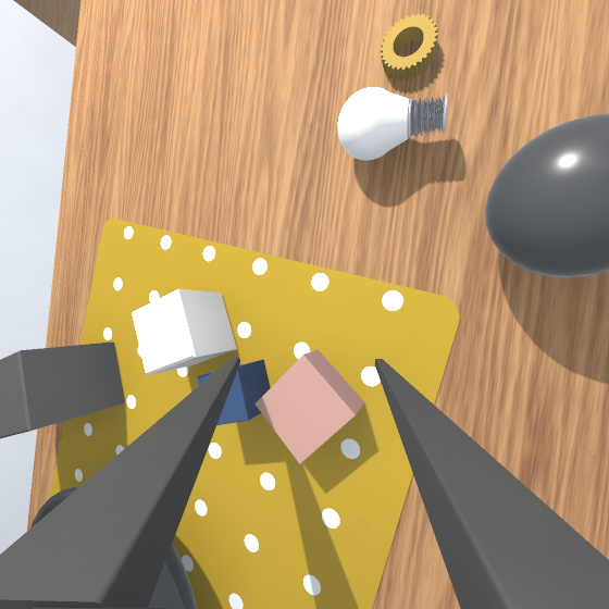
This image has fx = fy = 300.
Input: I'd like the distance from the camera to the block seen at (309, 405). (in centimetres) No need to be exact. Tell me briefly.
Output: Along the camera's viewing axis, the block seen at (309, 405) is 16 cm out.
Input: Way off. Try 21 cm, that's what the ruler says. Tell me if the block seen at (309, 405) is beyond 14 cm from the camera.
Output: yes
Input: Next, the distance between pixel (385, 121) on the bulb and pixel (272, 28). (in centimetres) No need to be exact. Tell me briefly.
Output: Taking depth into account, pixel (385, 121) on the bulb and pixel (272, 28) are 17 cm apart.
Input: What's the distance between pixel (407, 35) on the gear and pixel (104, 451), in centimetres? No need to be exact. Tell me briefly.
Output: Between pixel (407, 35) on the gear and pixel (104, 451), the distance is 49 cm.
